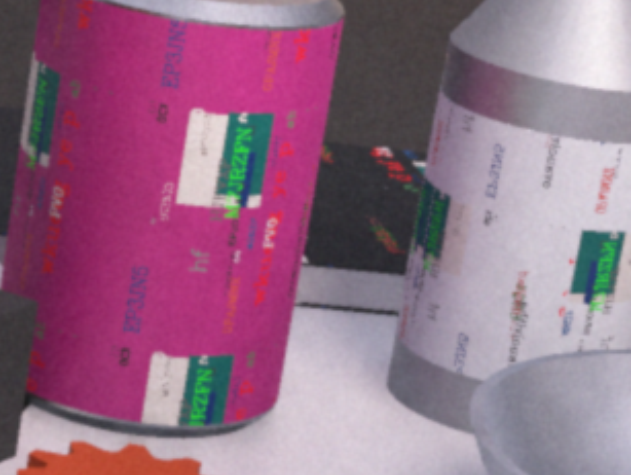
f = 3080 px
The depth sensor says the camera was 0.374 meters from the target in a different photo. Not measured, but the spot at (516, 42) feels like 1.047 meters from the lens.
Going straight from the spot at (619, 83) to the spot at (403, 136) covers 0.327 meters.
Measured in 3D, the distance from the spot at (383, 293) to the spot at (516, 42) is 0.129 meters.
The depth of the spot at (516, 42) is 0.776 meters.
